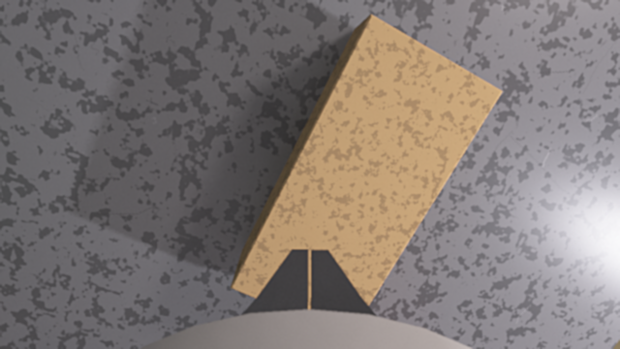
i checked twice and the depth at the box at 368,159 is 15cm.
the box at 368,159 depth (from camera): 15cm
